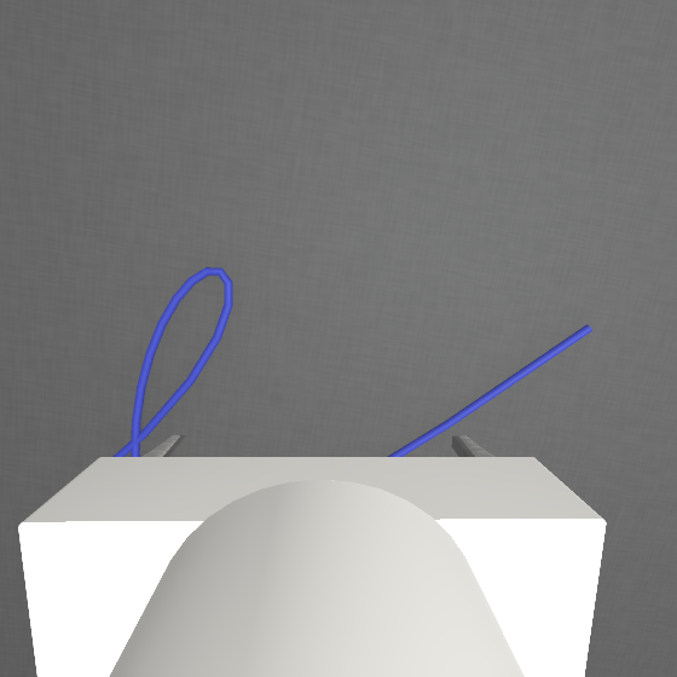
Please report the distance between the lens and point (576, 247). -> 25.6cm.
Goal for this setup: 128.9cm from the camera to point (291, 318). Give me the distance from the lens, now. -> 26.1cm.
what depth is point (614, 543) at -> 29.9cm.
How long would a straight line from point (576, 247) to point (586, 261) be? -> 1.2cm.
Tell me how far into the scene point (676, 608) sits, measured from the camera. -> 31.1cm.
